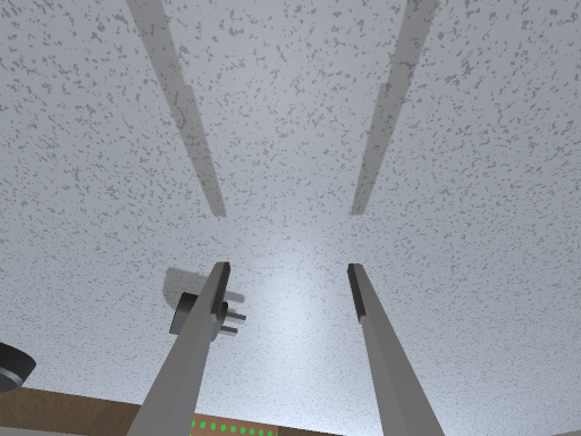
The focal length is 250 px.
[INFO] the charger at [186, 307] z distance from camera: 18 centimeters
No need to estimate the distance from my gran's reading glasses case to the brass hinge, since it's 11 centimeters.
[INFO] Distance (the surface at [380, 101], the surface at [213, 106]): 7 centimeters
